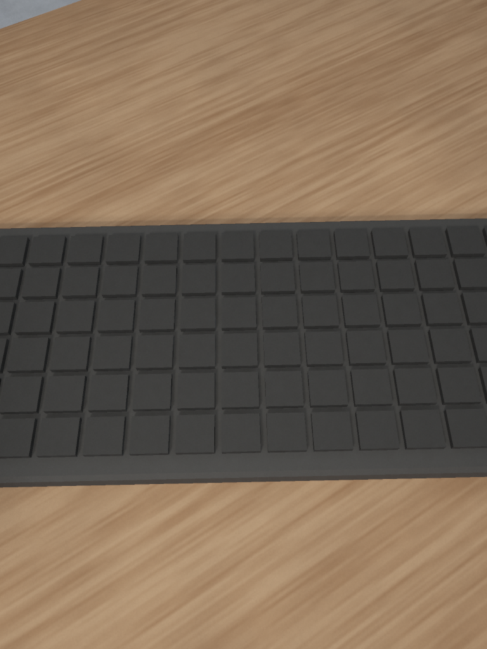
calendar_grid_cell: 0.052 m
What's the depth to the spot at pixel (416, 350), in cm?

23.7

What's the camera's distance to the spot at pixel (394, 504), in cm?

22.3

